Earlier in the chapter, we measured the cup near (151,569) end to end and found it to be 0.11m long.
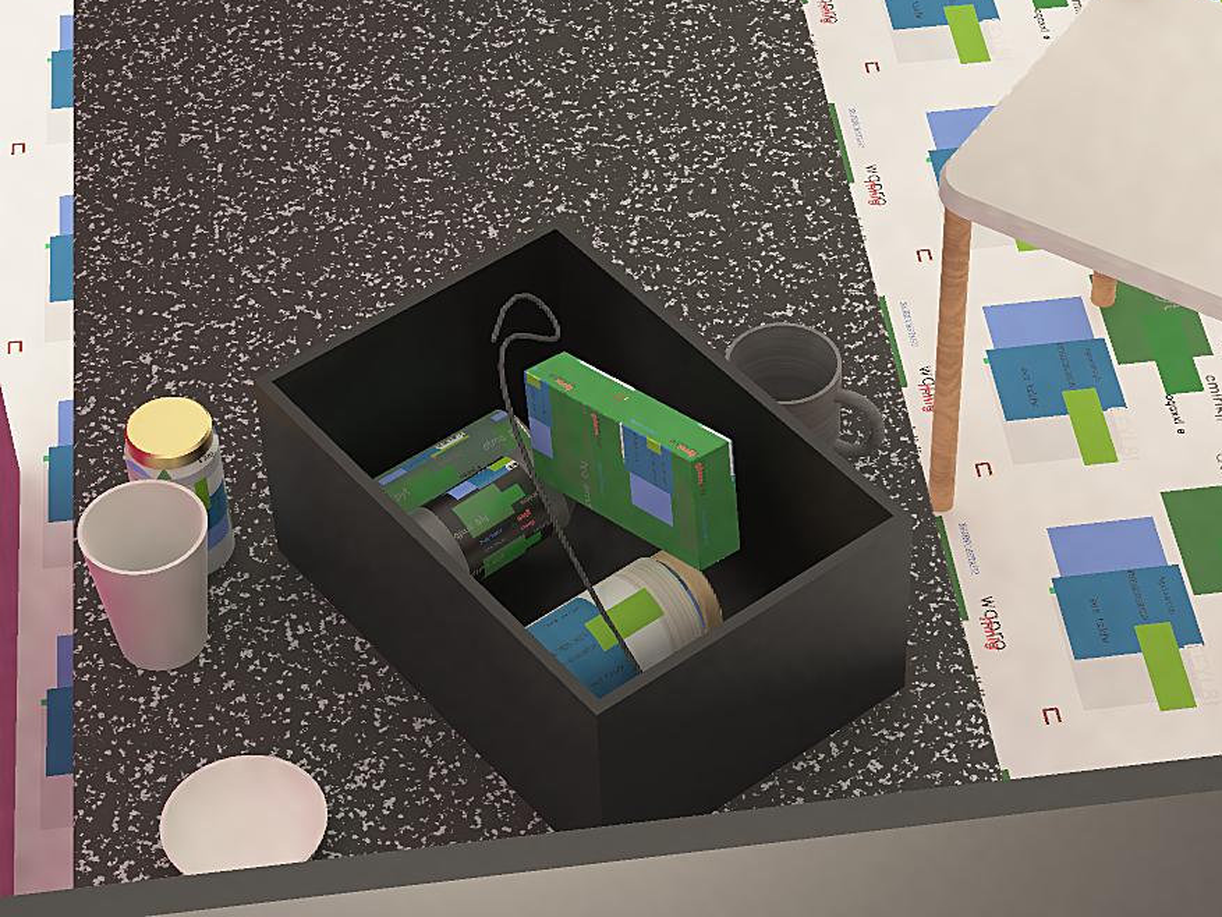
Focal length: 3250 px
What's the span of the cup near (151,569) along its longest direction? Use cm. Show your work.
True span = 11.0 cm, as given
So the length is 11.0 cm.
